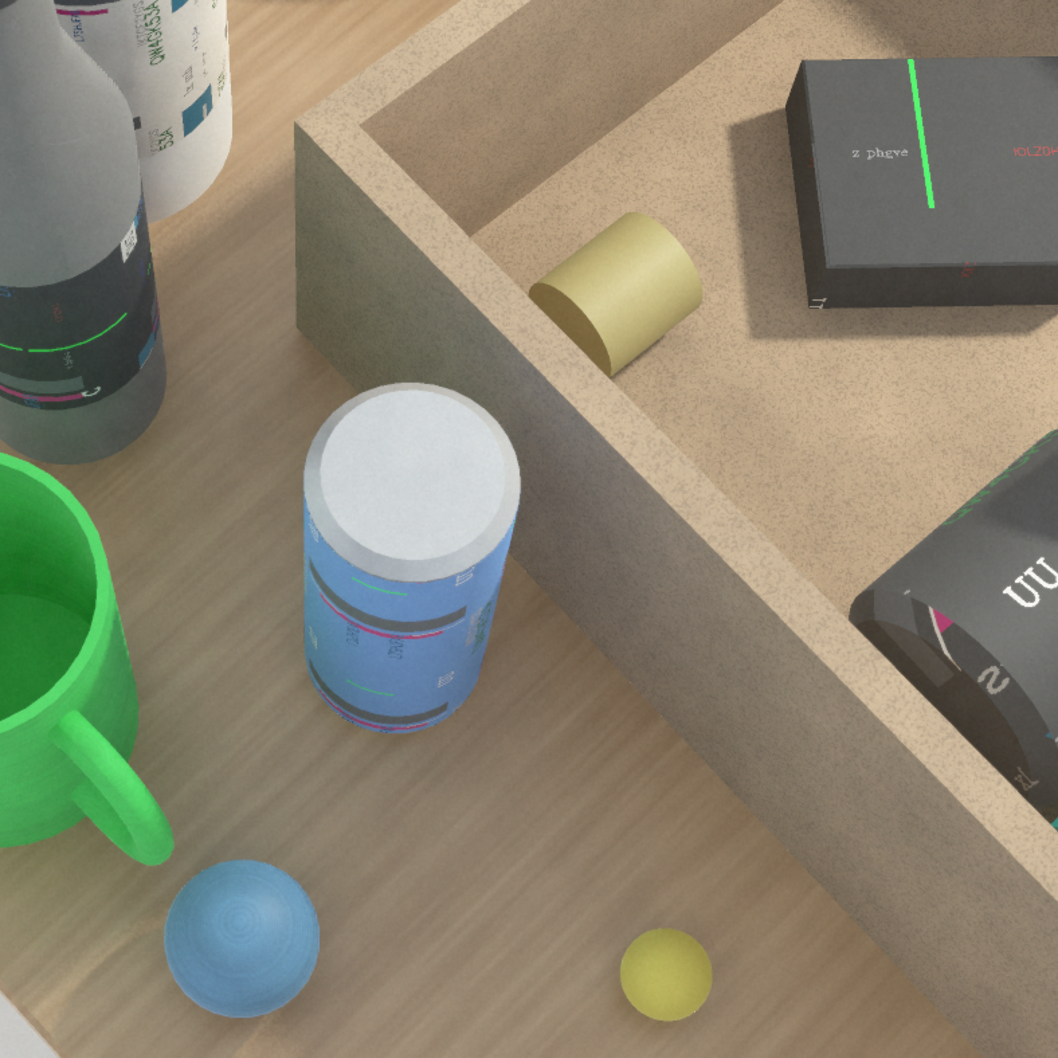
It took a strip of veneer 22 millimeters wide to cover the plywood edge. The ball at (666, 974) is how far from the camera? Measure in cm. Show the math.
Actual size ≈ 2.4 cm
Edge pixels: (625, 994), (705, 955)
Size in the image = √((705 - 625)² + (994 - 955)²) = 89 px
Focal length ≈ 2210 px
Depth = focal length × actual size / size in the image = 2210 × 2.4 / 89 = 59.6 cm
